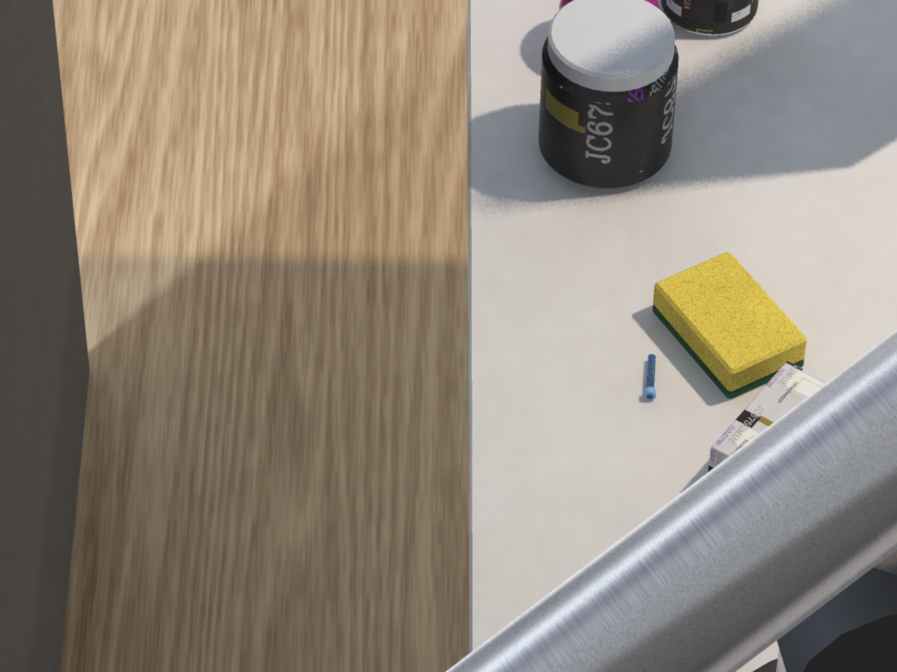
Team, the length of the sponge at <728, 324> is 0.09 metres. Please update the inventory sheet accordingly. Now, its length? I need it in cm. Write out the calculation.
Physical span = 9.0 cm (your figure)
So the length is 9.0 cm.
